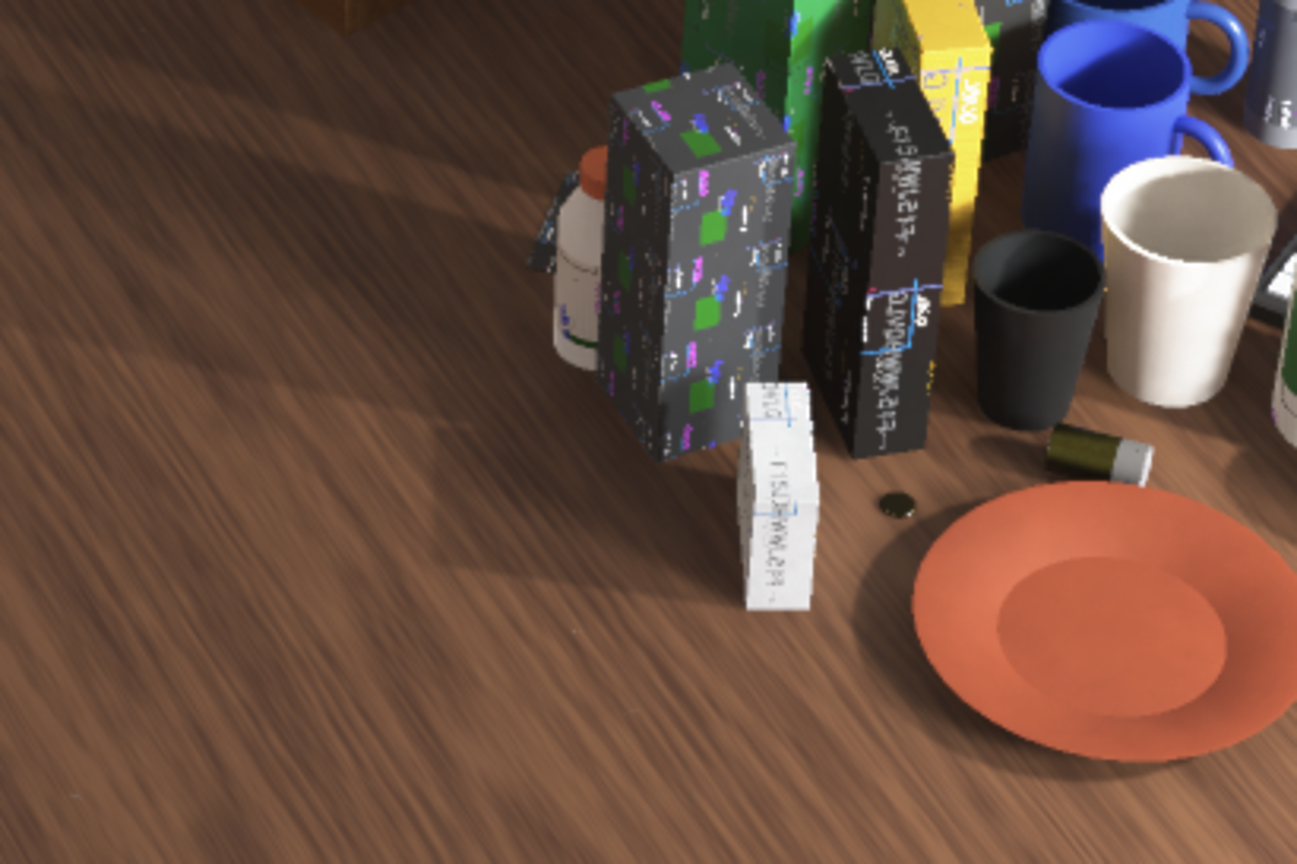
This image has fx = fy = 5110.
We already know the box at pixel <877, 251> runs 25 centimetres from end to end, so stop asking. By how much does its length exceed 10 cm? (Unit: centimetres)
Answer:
15 cm.
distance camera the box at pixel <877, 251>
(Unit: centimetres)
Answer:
Approximately 294 cm.
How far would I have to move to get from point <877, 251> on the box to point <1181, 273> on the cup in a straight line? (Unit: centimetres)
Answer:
Approximately 19 cm.
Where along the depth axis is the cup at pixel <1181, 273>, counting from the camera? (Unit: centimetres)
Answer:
Approximately 300 cm.
